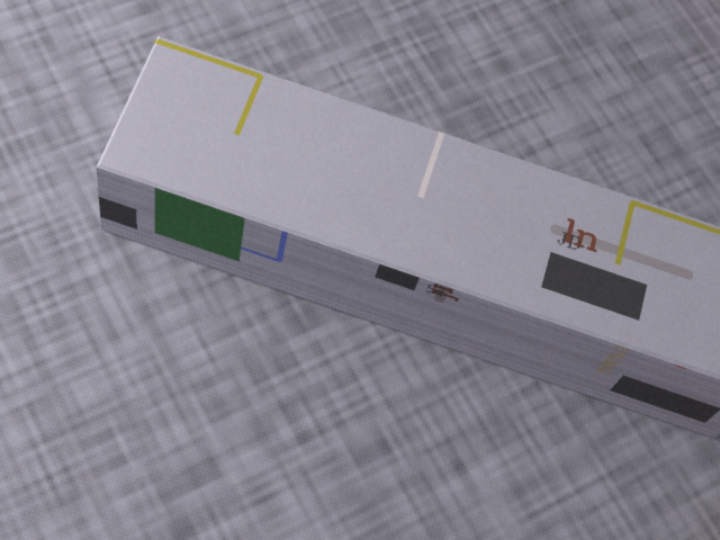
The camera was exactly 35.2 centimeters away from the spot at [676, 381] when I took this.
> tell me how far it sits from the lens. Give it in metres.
0.352 meters.
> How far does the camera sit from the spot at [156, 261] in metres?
Roughly 0.376 meters.
